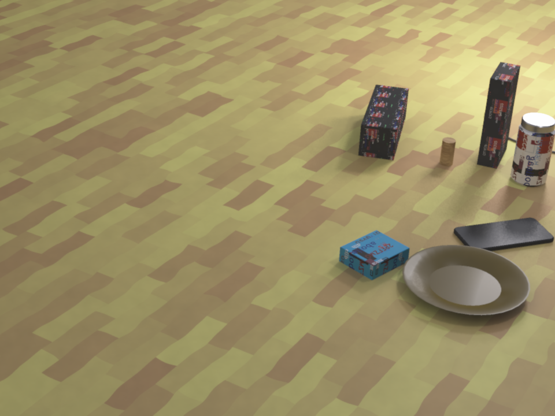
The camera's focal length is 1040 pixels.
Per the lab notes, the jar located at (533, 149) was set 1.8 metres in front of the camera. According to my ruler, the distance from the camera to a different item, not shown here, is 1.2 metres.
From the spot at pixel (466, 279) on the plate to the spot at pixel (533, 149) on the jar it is 0.36 metres.
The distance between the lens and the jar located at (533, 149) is 1.8 metres.
